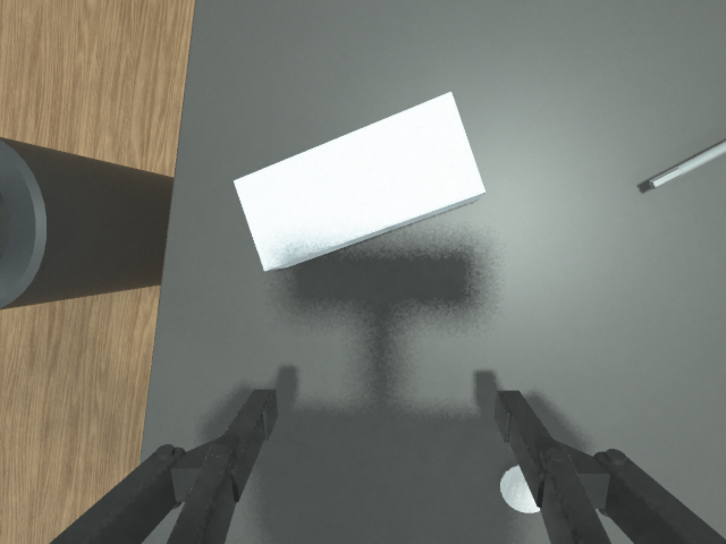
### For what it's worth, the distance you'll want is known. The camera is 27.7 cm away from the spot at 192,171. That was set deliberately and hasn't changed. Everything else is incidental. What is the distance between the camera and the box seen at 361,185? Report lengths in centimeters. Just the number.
22.1

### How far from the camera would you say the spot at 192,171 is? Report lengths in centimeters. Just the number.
27.7

